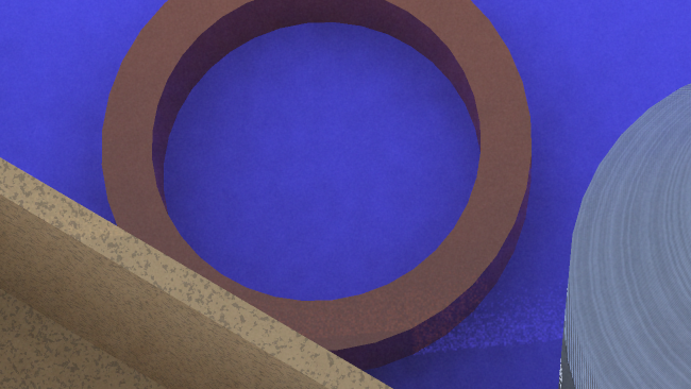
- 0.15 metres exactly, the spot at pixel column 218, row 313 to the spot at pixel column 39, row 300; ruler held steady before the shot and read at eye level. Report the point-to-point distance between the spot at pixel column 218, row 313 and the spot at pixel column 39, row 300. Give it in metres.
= 0.15
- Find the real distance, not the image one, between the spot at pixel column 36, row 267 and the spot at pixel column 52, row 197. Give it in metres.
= 0.077
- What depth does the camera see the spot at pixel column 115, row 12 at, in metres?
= 0.917
